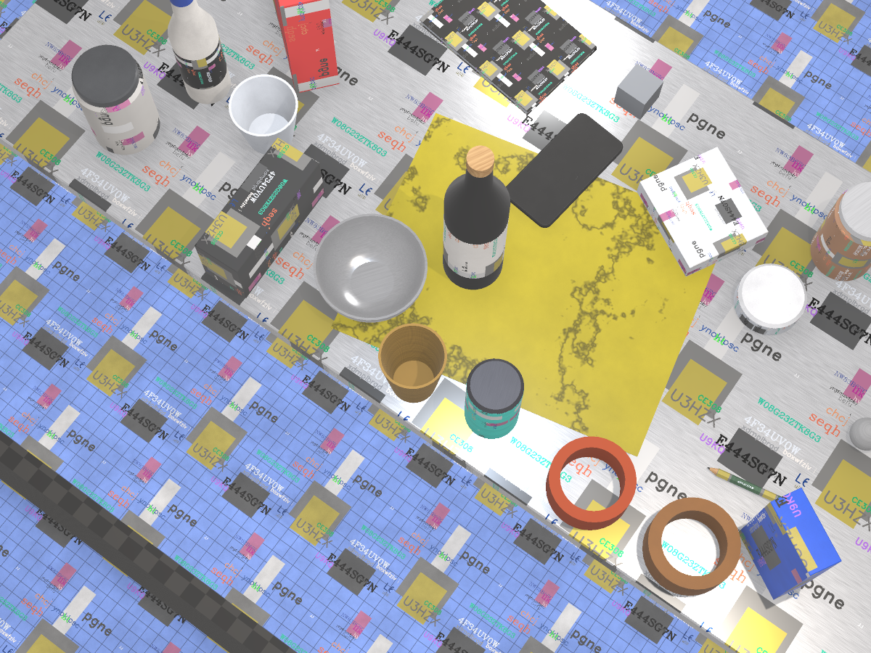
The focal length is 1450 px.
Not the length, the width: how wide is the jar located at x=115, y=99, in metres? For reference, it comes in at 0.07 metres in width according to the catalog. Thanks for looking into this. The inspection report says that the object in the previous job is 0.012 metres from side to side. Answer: 0.07 meters
